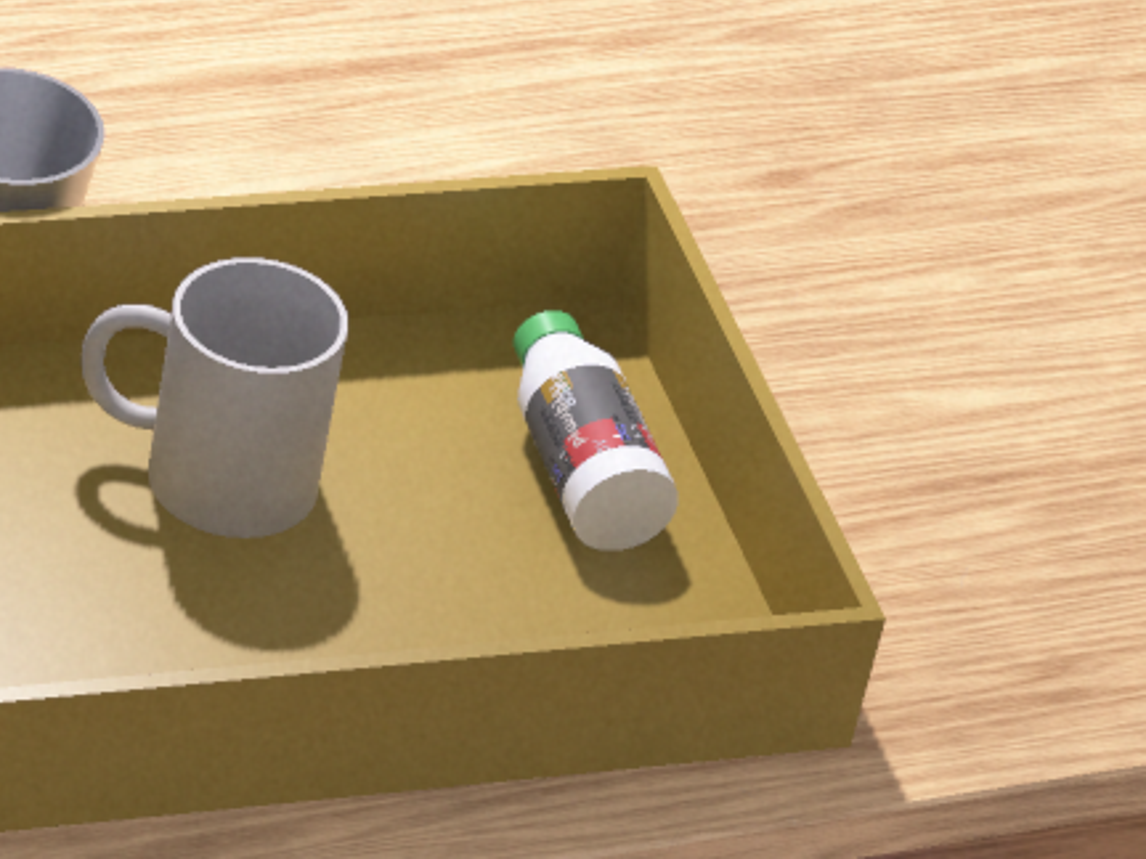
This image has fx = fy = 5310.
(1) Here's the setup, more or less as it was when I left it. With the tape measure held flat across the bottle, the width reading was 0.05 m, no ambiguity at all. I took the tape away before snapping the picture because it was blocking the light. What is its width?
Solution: 0.05 m wide.
